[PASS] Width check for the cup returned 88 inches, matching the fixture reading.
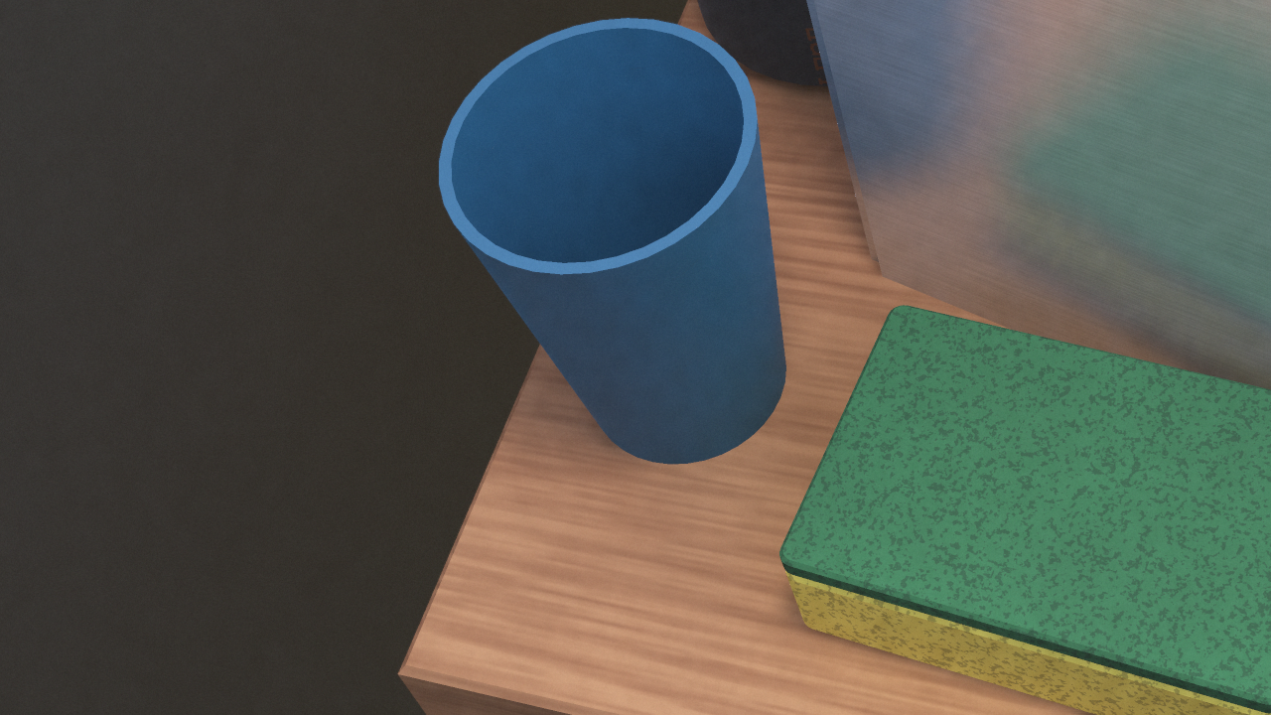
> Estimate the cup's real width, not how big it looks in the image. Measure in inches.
About 2.6 inches, going by the photo. Is 88 inches a typo?
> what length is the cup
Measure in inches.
4.3 inches
